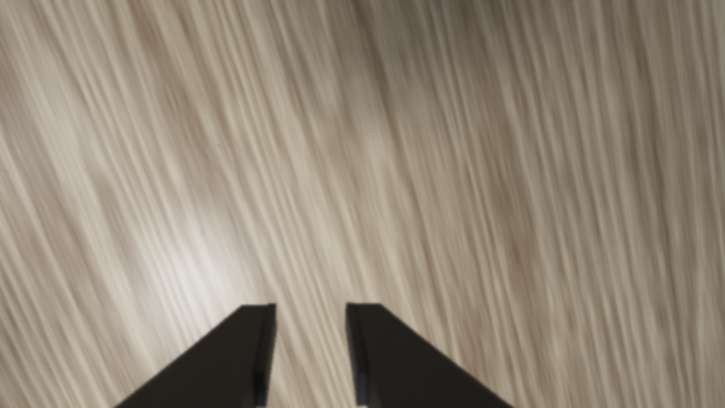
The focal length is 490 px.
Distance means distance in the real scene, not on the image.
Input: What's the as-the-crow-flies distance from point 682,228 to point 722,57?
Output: That's roughly 8.3 cm.
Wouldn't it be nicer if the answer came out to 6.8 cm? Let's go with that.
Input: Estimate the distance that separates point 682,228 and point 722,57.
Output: 8.3 cm
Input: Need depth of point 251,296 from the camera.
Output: Somewhere near 23.4 cm.
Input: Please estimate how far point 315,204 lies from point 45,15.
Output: About 13.9 cm.
